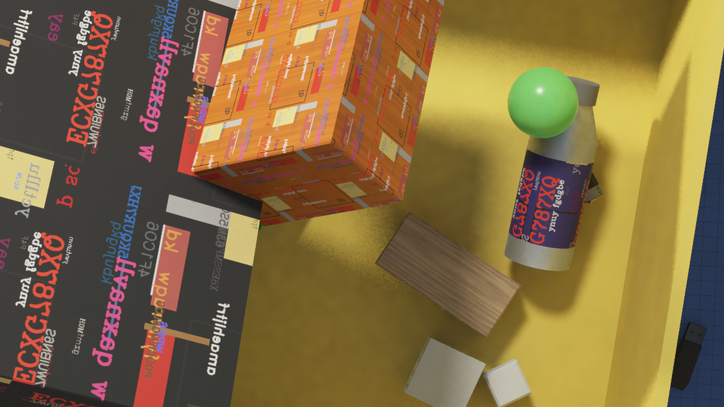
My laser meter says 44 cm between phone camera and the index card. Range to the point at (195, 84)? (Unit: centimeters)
About 88.6 centimetres.
